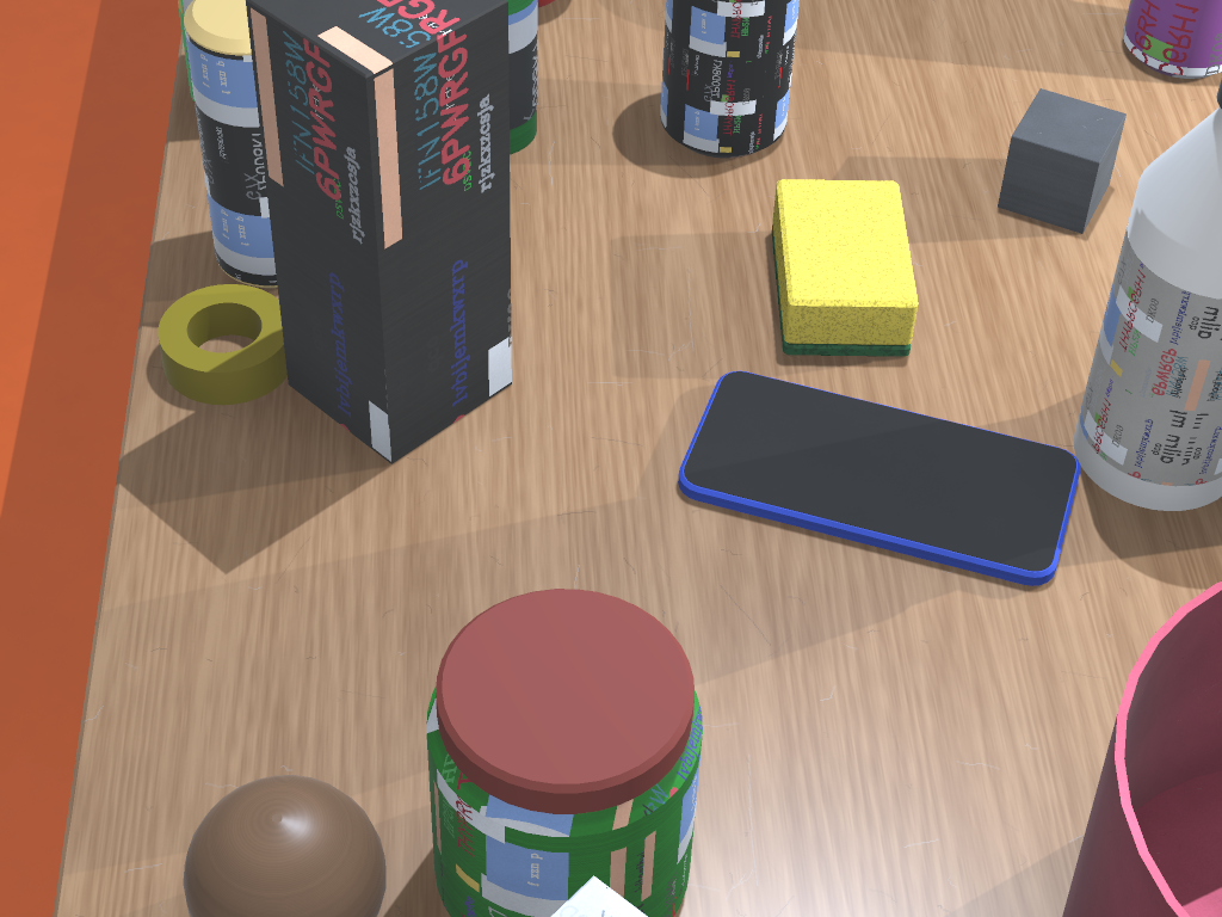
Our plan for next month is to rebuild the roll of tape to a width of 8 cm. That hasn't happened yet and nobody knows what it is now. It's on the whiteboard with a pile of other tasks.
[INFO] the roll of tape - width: 5 cm
